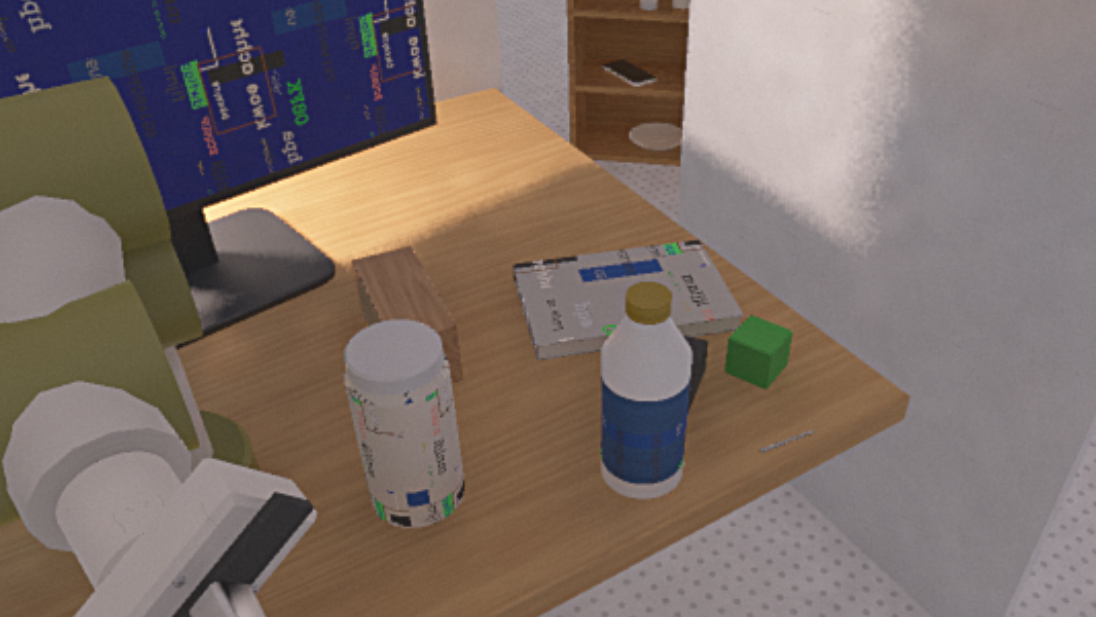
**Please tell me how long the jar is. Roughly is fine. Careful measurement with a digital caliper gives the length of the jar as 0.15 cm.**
I think there's been a mix-up: it looks like 0.15 m, not 0.15 cm.

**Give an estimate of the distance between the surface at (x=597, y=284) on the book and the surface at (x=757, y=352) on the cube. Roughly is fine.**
Approximately 0.18 m

